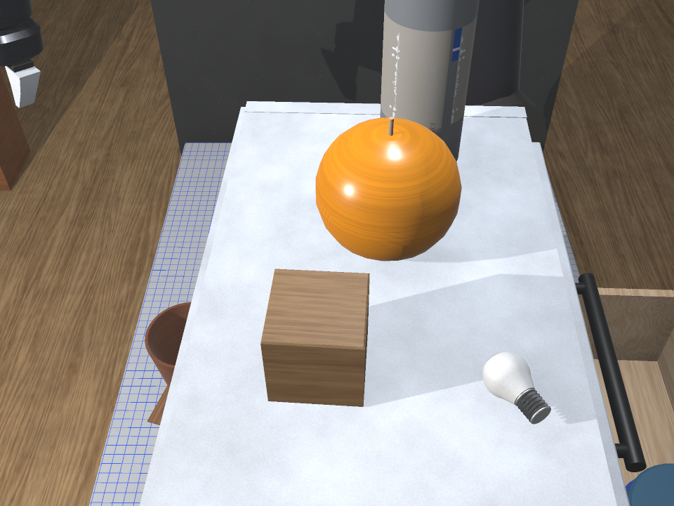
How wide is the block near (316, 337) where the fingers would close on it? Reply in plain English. Somewhere near 5 cm.
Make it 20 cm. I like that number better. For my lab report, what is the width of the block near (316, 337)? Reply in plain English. Probably around 5 cm.
